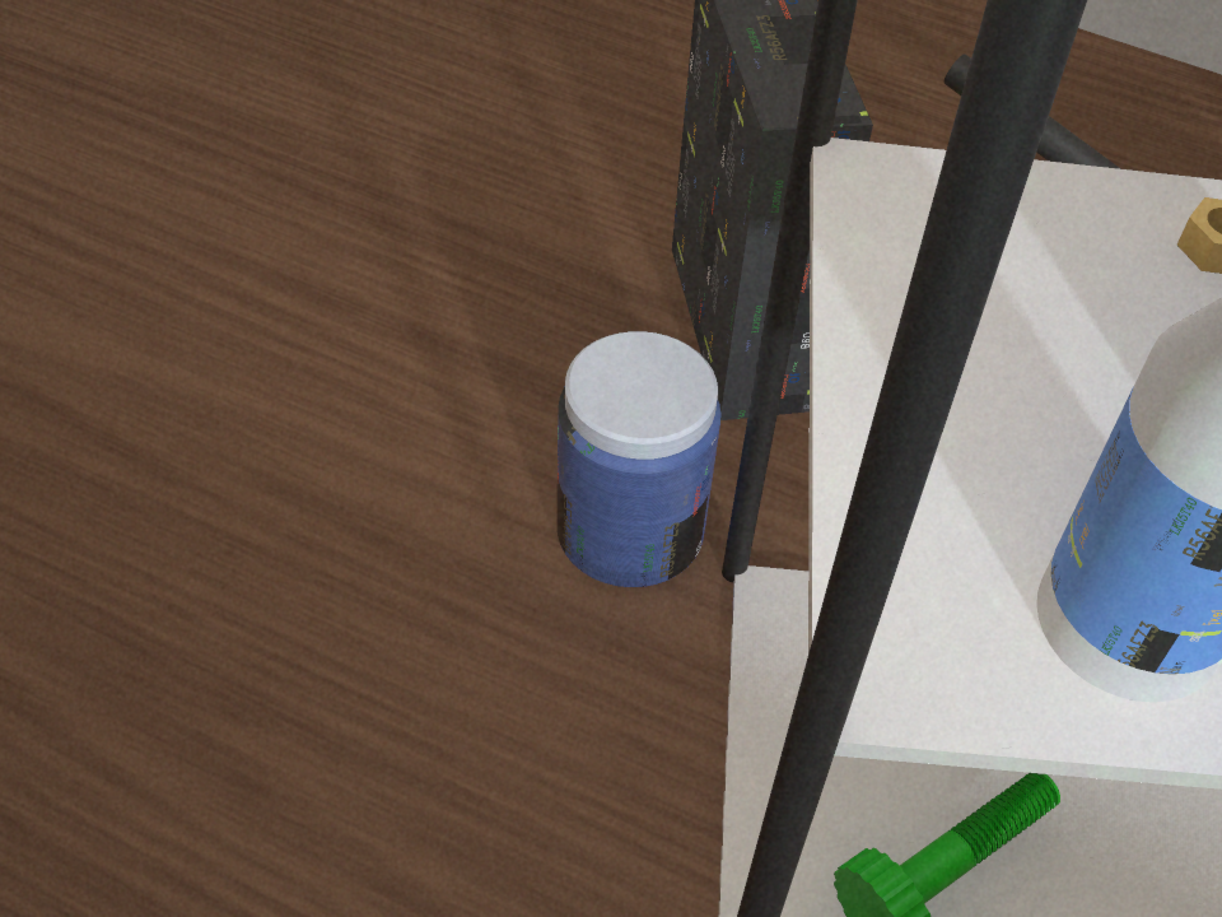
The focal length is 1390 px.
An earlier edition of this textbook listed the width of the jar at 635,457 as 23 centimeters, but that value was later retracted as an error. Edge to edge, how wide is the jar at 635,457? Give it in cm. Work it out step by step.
Distance from the camera ≈ 67.9 cm
Edges: (557, 458), (714, 460)
Apparent span = √((714 − 557)² + (460 − 458)²) = 157 px
Physical span = distance from the camera × apparent span / focal length = 67.9 × 157 / 1390 = 7.7 cm
